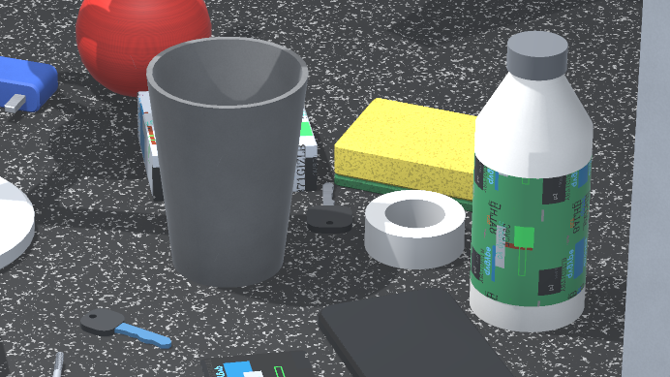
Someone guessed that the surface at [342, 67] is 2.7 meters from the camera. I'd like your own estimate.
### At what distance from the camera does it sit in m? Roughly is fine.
~2.1 meters

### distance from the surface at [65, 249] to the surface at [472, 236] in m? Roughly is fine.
~0.2 meters

